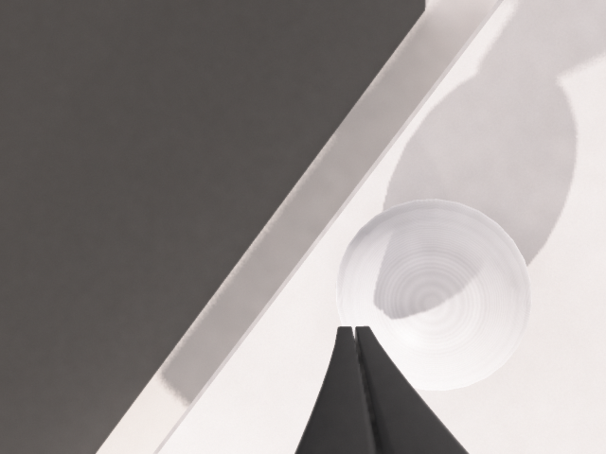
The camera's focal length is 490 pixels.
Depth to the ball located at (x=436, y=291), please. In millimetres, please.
122 millimeters
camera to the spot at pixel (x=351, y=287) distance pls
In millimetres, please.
137 millimeters
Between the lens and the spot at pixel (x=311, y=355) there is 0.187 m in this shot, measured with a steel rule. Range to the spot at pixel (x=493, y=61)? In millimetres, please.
175 millimeters
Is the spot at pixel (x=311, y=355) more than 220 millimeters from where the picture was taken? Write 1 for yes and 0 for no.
0
